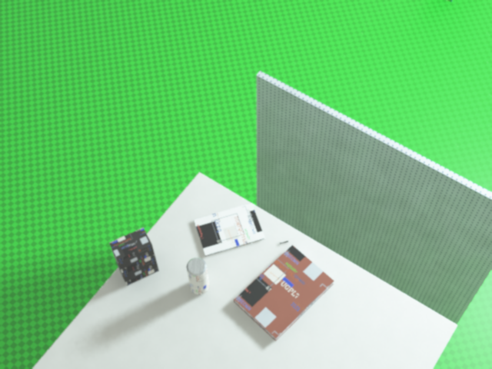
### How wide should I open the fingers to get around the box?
0.1 meters.

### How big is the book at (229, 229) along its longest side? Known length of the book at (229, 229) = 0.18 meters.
0.18 meters.

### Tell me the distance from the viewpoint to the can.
1.95 meters.

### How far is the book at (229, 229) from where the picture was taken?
2.16 meters.

